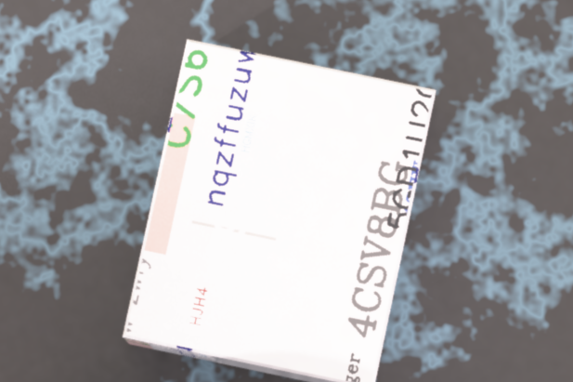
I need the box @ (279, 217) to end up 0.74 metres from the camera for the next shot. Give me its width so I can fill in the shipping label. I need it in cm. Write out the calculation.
Distance from the camera ≈ 80.1 cm
Edges: (155, 190), (403, 242)
Apparent span = √((403 - 155)² + (242 - 190)²) = 253 px
Focal length ≈ 2800 px
Real span = distance from the camera · apparent span / focal length = 80.1 · 253 / 2800 = 7.2 cm
